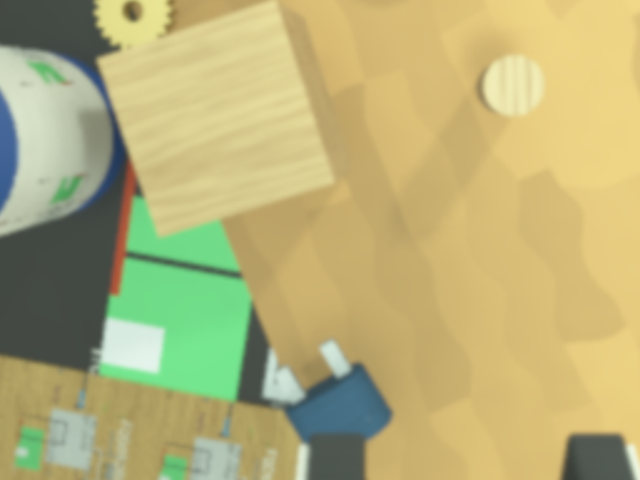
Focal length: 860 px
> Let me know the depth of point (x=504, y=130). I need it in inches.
Around 13.3 inches.
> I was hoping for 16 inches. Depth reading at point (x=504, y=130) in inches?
Around 13.3 inches.
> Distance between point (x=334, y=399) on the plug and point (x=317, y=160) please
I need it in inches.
Around 4.1 inches.
